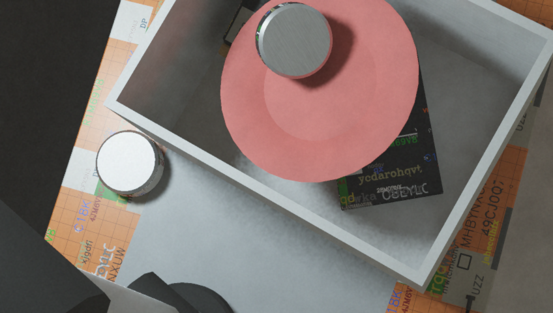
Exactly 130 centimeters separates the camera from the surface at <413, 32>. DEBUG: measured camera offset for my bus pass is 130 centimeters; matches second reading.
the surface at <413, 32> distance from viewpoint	130 centimeters
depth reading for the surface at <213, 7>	123.9 centimeters
